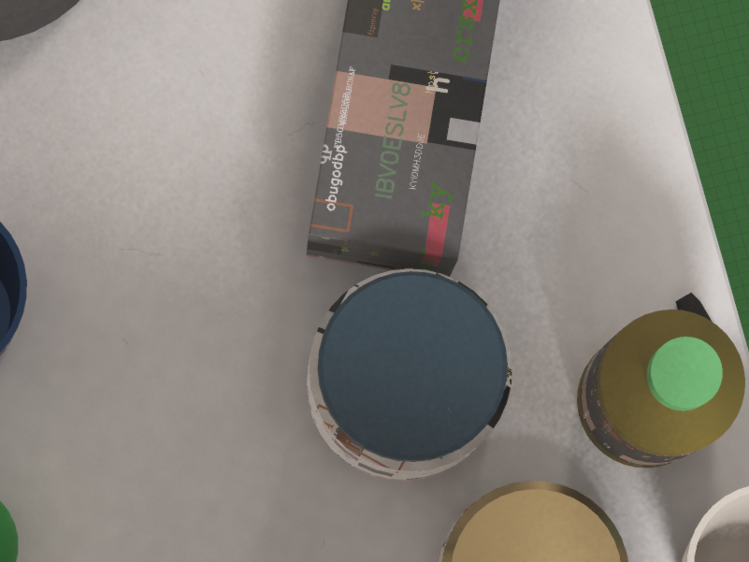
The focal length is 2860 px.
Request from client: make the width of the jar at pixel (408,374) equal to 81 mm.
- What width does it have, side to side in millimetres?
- Around 98 mm across.
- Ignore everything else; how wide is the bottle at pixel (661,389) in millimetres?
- 61 mm or so.
